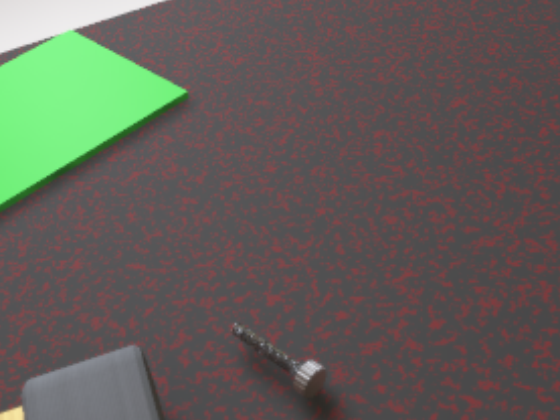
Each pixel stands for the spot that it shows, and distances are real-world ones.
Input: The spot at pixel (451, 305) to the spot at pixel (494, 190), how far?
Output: roughly 0.04 m
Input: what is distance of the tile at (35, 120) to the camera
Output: roughly 0.243 m
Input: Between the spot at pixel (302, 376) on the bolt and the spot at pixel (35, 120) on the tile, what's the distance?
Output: roughly 0.143 m
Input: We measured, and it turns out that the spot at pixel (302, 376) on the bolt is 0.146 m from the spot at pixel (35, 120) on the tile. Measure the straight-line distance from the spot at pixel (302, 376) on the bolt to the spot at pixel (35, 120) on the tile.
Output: 0.146 m
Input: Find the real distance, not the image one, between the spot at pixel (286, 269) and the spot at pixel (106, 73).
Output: roughly 0.122 m
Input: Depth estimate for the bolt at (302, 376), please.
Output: roughly 0.154 m
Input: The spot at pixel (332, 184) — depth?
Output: roughly 0.208 m
